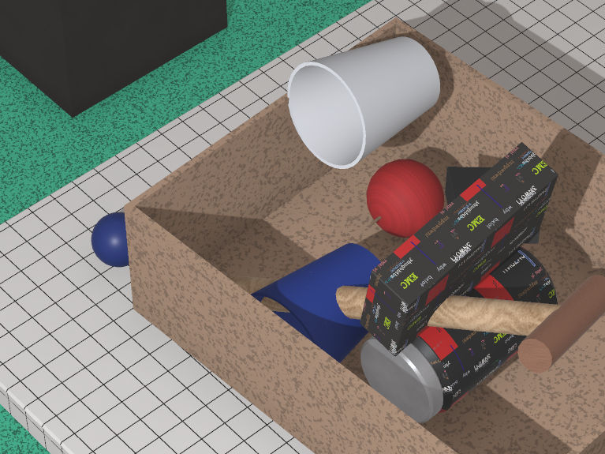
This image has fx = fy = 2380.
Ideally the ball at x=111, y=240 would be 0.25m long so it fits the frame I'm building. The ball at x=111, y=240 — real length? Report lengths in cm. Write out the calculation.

Depth: about 190.5 cm
Edge pixels: (106, 214), (111, 266)
Size in the image = sqrt((111 - 106)^2 + (266 - 214)^2) = 52 px
Physical size = depth * size in the image / focal length = 190.5 * 52 / 2380 = 4.2 cm
